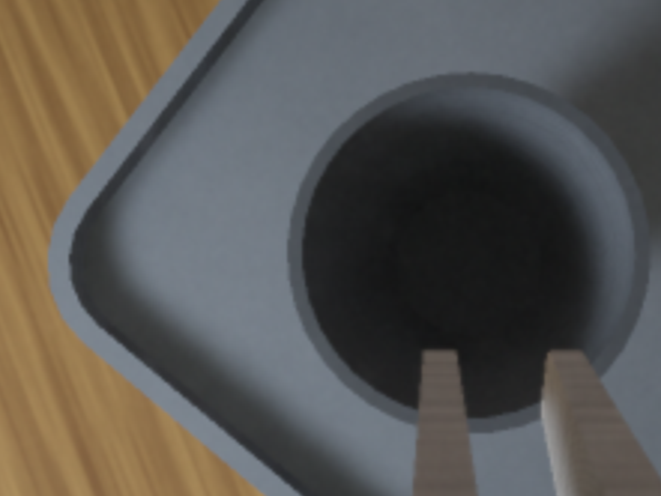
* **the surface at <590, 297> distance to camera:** 172 mm.
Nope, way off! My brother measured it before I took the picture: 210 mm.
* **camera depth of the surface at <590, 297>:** 210 mm.
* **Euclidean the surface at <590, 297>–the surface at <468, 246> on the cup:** 83 mm.
